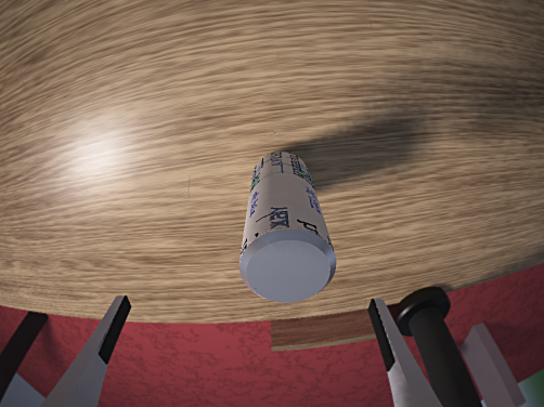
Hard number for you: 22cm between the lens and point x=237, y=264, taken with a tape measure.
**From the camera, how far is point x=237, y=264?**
22cm

